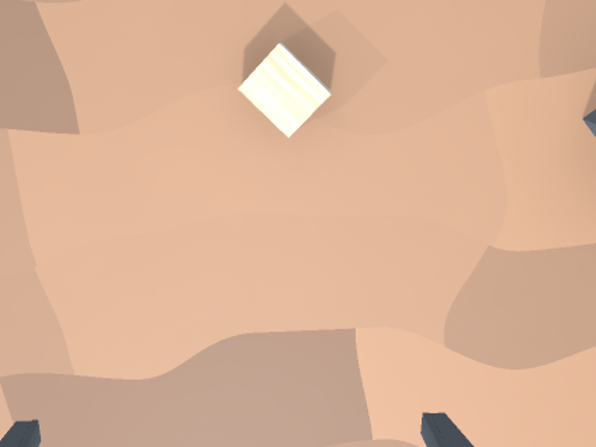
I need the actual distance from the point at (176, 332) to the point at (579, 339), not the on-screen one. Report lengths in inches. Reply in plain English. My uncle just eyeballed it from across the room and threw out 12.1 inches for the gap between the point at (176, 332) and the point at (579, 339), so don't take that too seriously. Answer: The segment joining the point at (176, 332) and the point at (579, 339) has a length of 6.7 inches.
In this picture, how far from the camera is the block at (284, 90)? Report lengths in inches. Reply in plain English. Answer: The distance between the lens and the block at (284, 90) is 9.7 inches.
